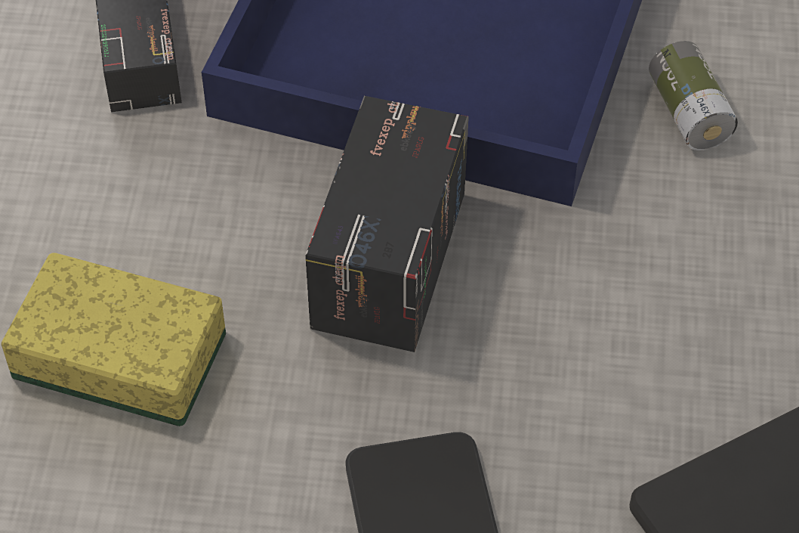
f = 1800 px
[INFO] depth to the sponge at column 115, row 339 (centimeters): 97.8
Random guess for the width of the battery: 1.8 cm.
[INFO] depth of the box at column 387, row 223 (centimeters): 97.3
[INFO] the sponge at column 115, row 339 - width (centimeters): 7.4
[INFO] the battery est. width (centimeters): 3.2
